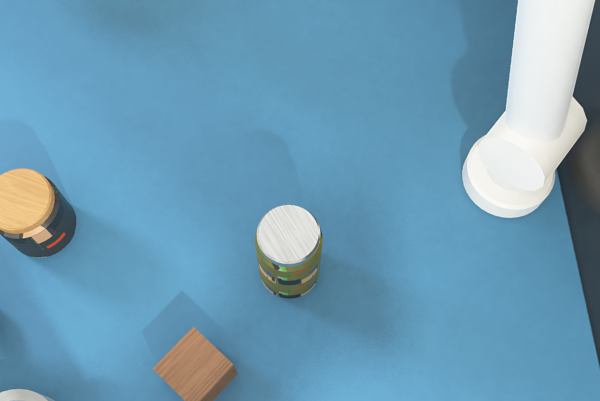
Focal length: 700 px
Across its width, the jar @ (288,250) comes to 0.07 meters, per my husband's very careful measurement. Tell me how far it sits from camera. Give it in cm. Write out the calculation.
True size: about 7.0 cm (your figure)
Edge pixels: (256, 251), (321, 251)
Size in the image = 321 - 256 = 65 px
Distance = focal length * true size / size in the image = 700 * 7.0 / 65 = 75.4 cm
